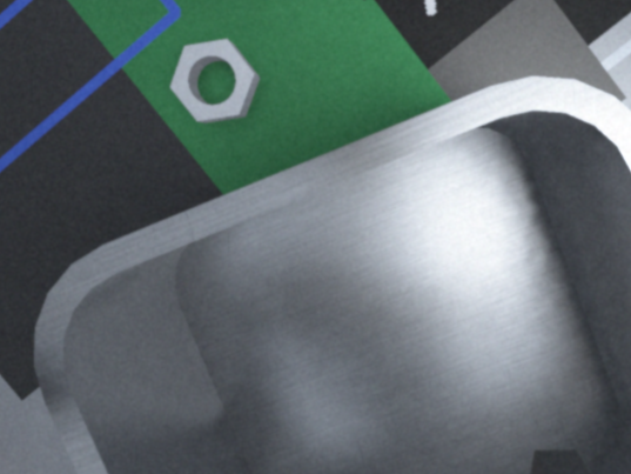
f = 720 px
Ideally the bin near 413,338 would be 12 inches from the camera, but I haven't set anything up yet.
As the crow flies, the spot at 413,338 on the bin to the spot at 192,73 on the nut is 3.6 inches.
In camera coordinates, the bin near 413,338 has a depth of 7.8 inches.
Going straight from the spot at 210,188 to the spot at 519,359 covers 3.8 inches.
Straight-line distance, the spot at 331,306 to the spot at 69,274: 3.5 inches.
